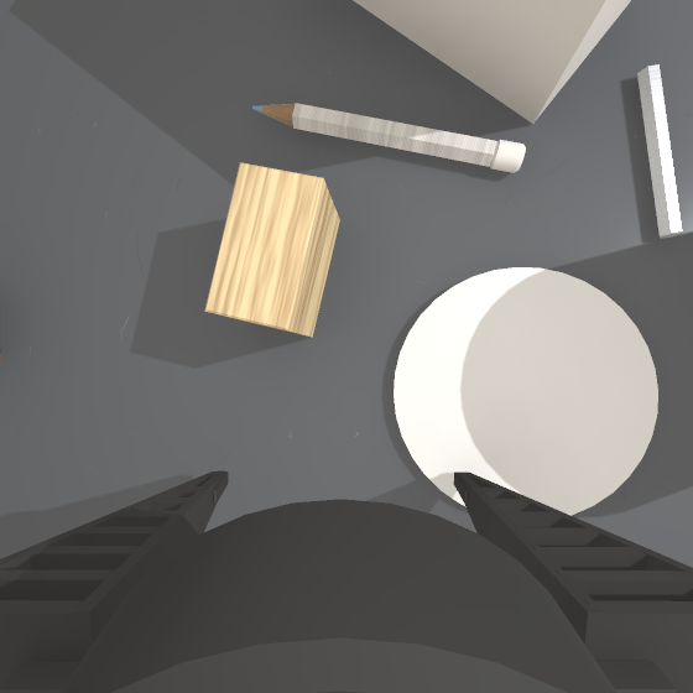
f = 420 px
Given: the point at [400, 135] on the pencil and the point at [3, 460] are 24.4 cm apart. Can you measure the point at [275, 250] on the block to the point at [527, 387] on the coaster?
Around 11.7 cm
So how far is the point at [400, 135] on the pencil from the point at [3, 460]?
24.4 cm
